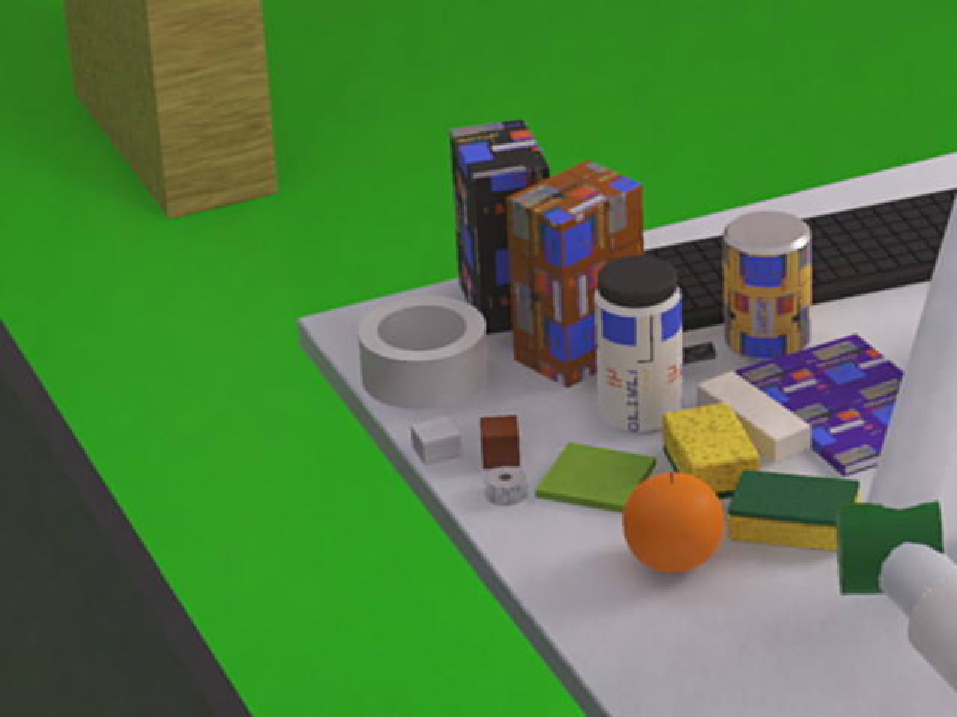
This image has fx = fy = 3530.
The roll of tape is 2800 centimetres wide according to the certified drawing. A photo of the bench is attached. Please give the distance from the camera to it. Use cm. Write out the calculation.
2800 centimetres can't be right, so I'll go by the picture.
Physical size ≈ 10.5 cm
Opposite edges: (361, 357), (486, 347)
Size in pixels = sqrt((486 - 361)^2 + (357 - 347)^2) = 125 px
Distance = focal length * physical size / size in pixels = 3530 * 10.5 / 125 = 296.5 cm
